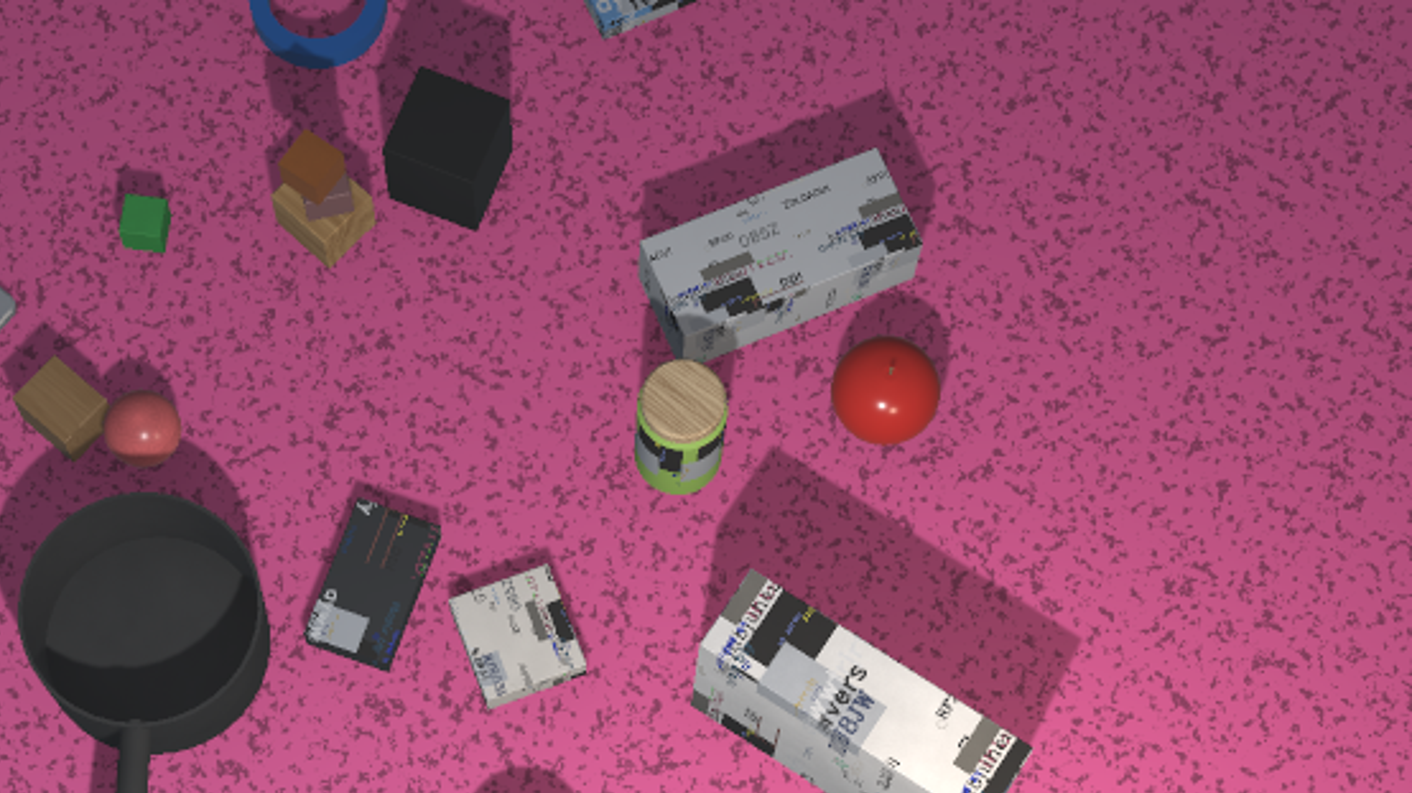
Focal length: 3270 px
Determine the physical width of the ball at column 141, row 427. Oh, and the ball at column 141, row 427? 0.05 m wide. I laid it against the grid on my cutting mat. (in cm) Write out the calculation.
Physical size = 5.0 cm (from the question)
There's nothing to calculate: the width is 5.0 cm.
